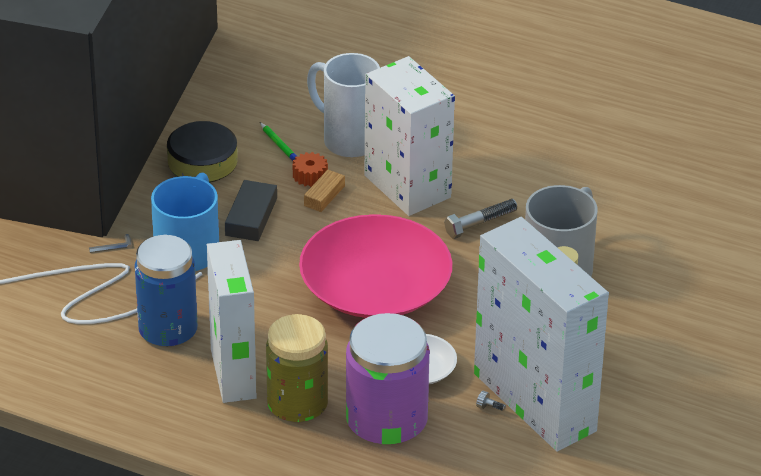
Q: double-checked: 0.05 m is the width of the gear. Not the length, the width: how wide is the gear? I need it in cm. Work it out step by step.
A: True size ≈ 5.0 cm (as stated)
There's nothing to calculate: the width is 5.0 cm.
